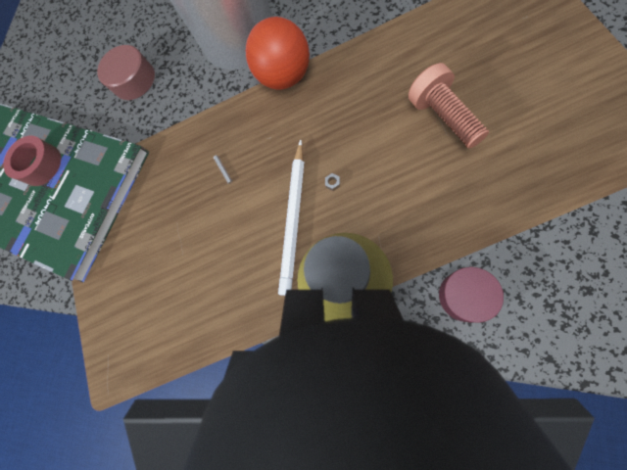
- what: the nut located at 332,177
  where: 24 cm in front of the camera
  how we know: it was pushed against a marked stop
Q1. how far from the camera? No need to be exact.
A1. The range from the camera to the nut located at 332,177 is 24 cm.

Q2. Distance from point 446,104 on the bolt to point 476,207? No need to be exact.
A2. The distance from point 446,104 on the bolt to point 476,207 is 7 cm.

